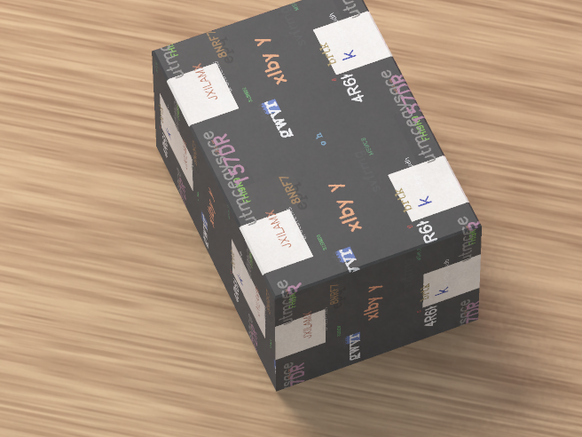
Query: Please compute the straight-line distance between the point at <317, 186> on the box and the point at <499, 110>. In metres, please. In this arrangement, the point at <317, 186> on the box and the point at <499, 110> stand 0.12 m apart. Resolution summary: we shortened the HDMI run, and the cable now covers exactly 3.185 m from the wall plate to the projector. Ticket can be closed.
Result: 0.12m
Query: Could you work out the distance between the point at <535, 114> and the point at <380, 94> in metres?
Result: About 0.09m
